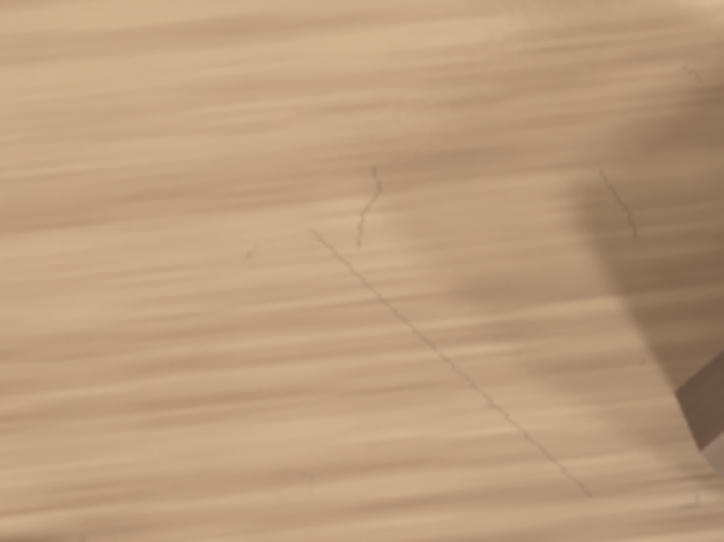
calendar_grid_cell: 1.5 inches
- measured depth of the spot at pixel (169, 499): 9 inches
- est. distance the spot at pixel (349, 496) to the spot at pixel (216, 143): 2 inches
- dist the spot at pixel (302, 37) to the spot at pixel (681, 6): 2 inches
